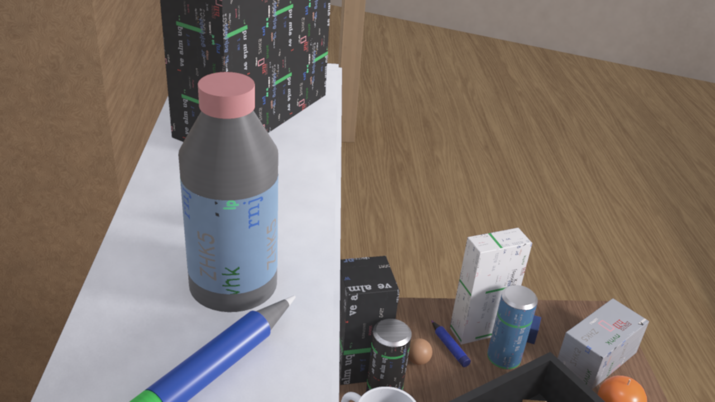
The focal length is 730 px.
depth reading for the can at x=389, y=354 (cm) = 98.1
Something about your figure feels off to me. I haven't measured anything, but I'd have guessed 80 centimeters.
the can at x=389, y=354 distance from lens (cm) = 98.1
